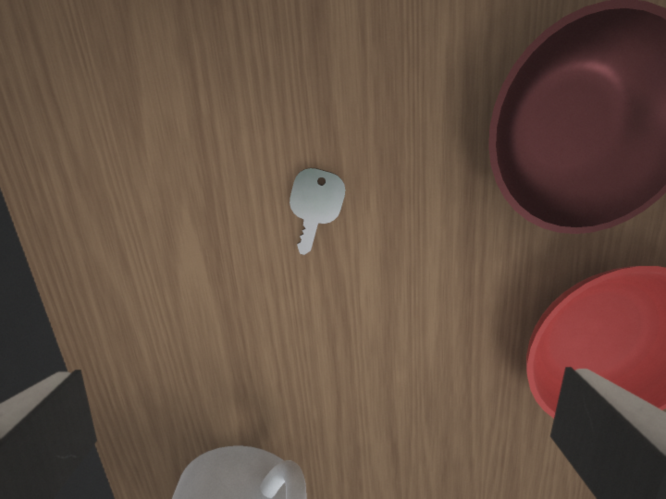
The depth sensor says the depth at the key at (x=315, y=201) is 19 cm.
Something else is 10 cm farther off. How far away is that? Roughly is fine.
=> 29 cm
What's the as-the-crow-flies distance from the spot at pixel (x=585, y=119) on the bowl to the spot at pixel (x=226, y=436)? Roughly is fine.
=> About 27 cm
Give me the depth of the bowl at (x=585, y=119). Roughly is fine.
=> About 18 cm
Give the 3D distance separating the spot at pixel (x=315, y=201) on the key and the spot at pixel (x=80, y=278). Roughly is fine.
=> About 14 cm
